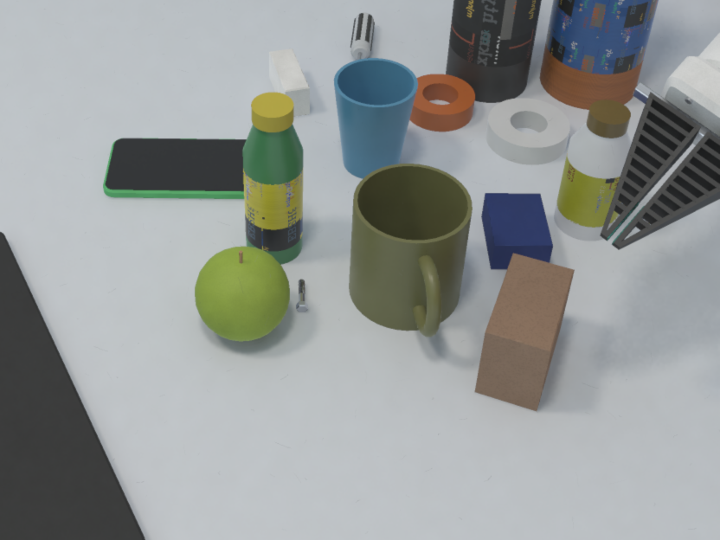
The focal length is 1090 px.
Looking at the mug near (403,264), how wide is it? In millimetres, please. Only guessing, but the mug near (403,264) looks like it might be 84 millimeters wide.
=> 80 millimeters
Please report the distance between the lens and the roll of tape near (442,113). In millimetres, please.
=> 950 millimeters
